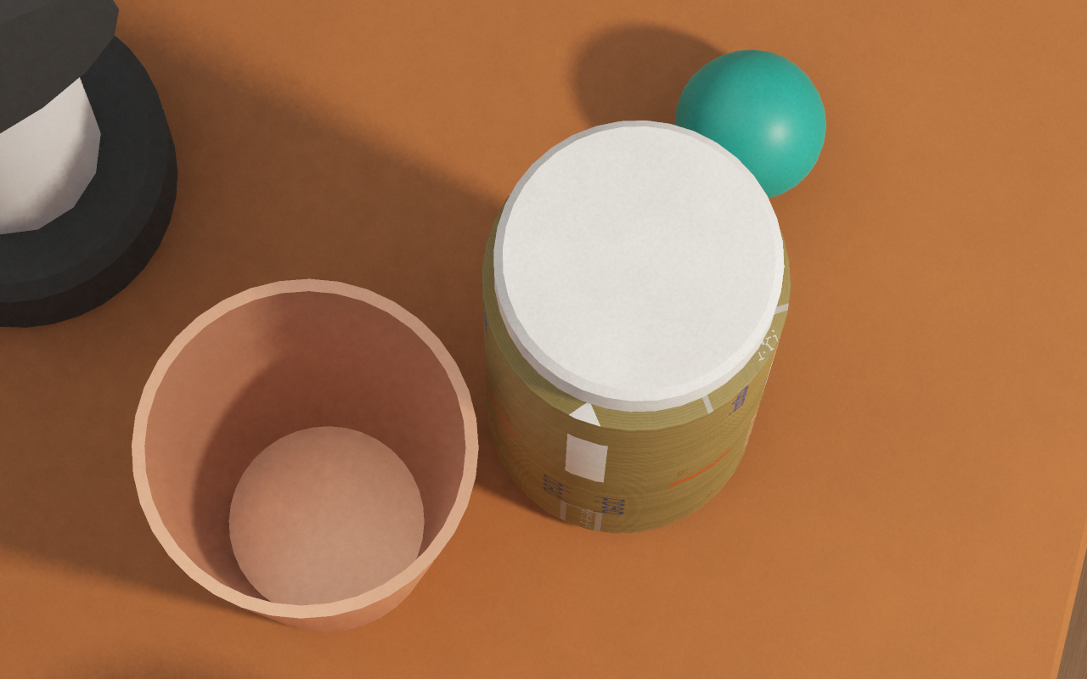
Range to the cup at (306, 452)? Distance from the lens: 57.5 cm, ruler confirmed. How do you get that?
Distance ≈ 57.5 cm (your figure)
There's nothing to calculate: the depth is 57.5 cm.
